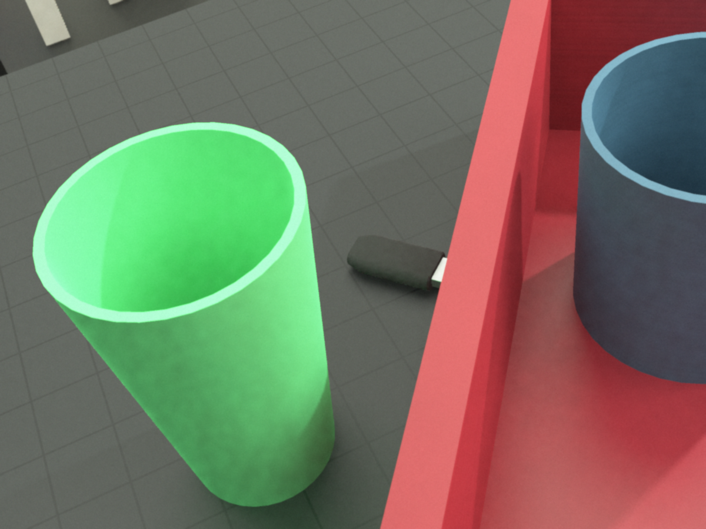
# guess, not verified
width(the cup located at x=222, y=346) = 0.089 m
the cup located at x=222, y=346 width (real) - 0.066 m
